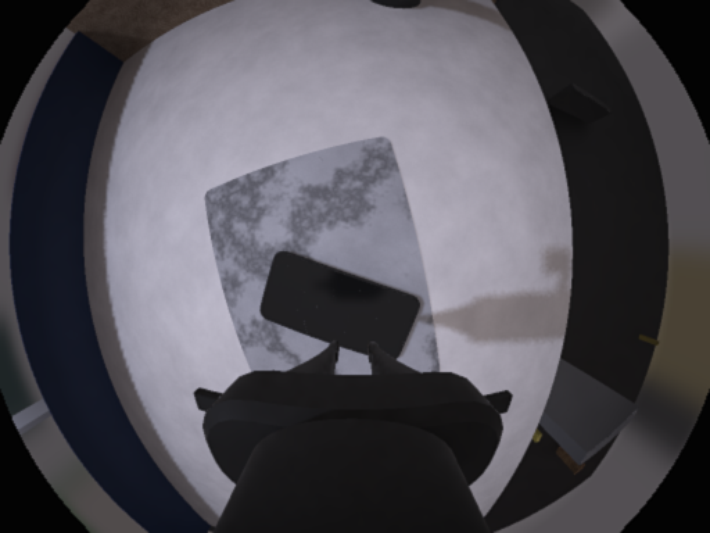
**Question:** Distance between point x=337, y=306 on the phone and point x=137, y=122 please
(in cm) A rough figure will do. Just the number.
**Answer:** 44

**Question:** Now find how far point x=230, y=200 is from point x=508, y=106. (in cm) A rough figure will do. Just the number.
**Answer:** 36

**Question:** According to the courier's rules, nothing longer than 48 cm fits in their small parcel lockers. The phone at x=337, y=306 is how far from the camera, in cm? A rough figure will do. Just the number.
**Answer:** 22

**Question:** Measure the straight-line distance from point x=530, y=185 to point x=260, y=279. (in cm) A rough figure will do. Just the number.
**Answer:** 34

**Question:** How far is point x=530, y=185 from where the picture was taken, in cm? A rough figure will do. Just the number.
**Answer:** 22

